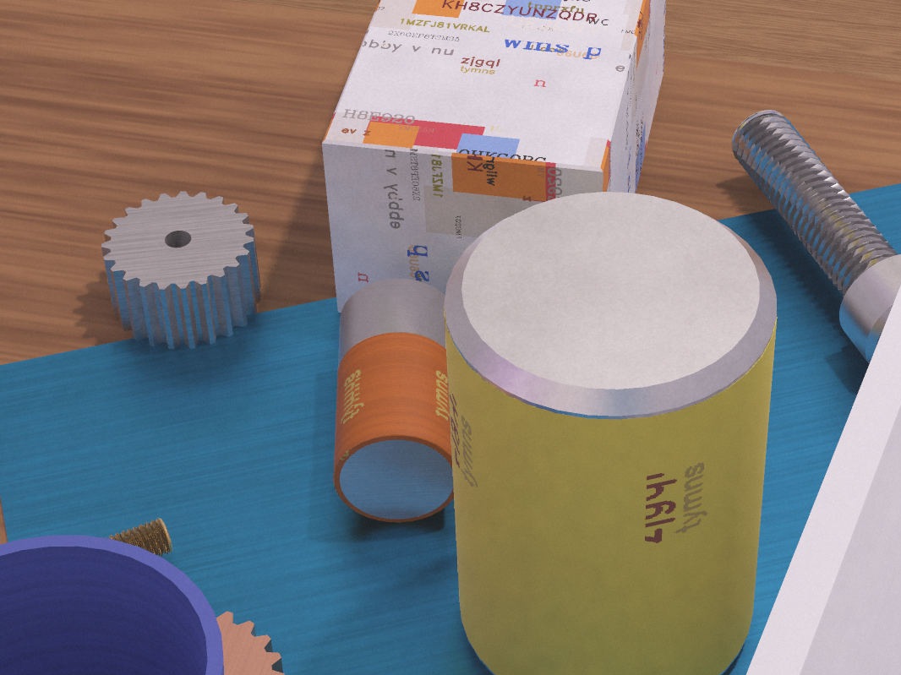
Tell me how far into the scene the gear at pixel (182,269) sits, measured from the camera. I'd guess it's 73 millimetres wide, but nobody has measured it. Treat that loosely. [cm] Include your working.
Real span ≈ 4.2 cm
Edge pixels: (108, 282), (256, 257)
Span in the image = sqrt((256 - 108)^2 + (282 - 257)^2) = 150 px
Focal length ≈ 2270 px
Distance = focal length * real span / span in the image = 2270 * 4.2 / 150 = 63.6 cm
